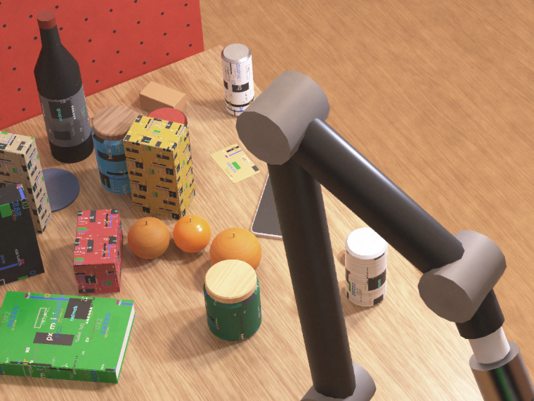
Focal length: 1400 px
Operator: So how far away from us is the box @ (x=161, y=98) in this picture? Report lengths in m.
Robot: ~2.53 m
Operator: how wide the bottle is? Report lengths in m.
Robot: ~0.07 m
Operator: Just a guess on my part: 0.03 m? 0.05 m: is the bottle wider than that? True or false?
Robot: True
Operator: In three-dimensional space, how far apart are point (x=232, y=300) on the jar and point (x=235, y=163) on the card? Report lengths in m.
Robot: ~0.41 m
